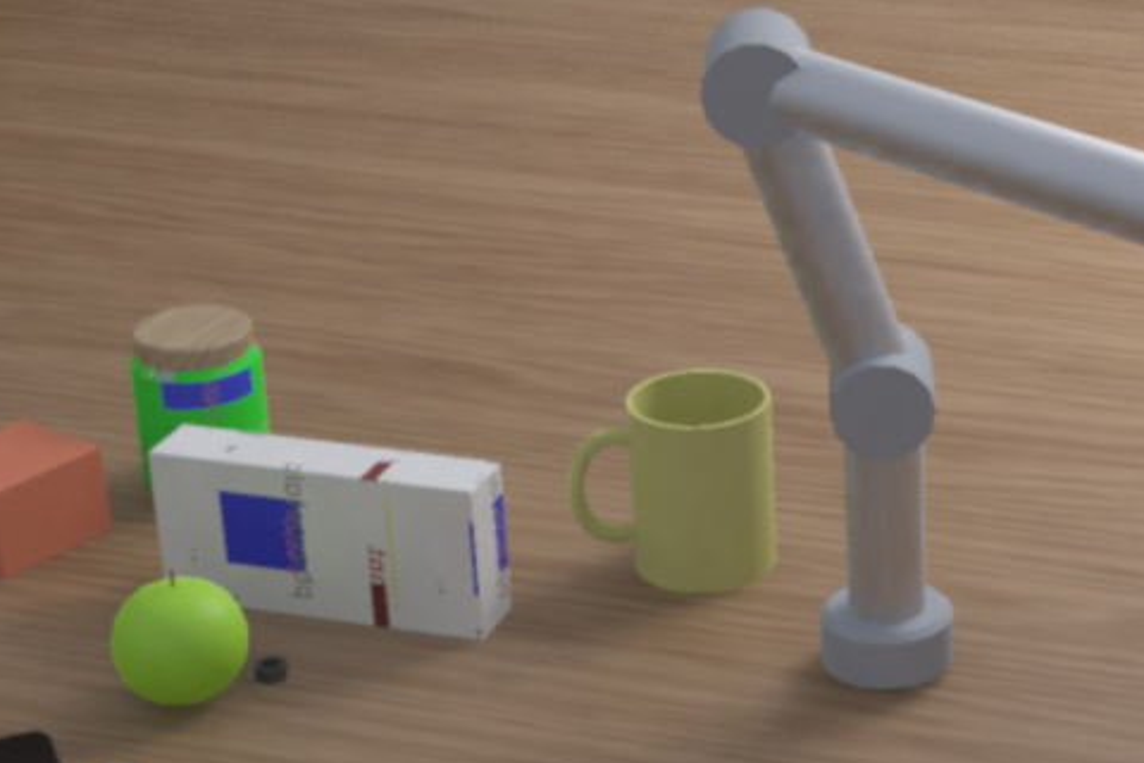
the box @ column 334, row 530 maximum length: 0.2 m
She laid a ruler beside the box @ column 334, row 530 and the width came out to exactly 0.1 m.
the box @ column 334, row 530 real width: 0.1 m
